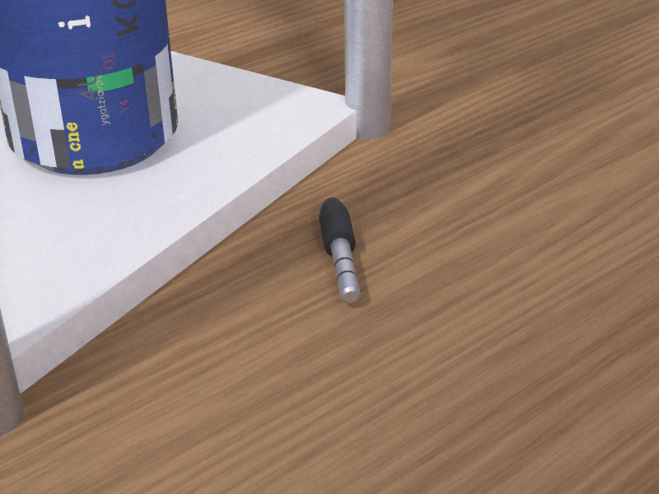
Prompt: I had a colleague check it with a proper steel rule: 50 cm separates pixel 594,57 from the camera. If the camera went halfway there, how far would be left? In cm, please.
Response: 25 cm.

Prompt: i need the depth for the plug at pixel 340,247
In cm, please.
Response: About 35.2 cm.

